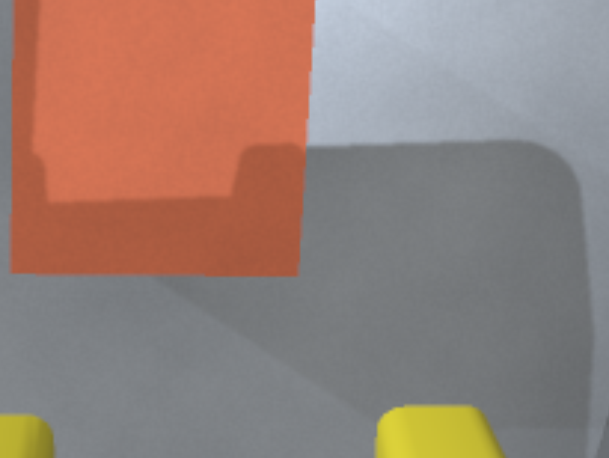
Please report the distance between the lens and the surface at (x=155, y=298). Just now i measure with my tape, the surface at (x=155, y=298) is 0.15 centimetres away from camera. It looks closer to 25.1 centimetres, so I'd double-check that 0.15 centimetres.
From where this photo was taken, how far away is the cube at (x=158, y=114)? 19.9 centimetres.
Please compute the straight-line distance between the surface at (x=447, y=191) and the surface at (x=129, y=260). 7 centimetres.
